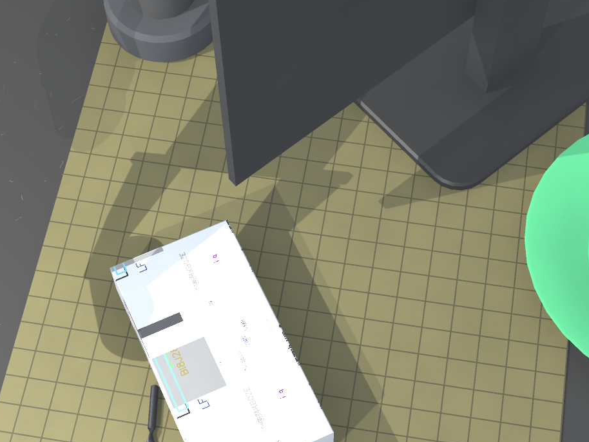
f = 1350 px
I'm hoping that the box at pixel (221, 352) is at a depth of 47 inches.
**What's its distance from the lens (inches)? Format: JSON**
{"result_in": 37.3}

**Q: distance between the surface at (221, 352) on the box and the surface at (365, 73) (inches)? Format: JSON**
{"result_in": 8.8}

